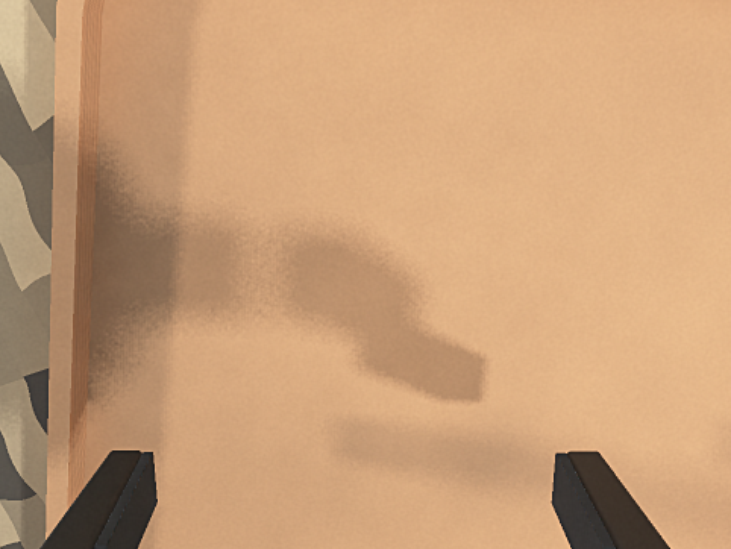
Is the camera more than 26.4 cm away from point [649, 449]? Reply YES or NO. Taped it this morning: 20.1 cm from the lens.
NO
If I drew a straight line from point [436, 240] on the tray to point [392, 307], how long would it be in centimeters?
2.1 cm
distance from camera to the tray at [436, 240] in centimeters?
17.9 cm
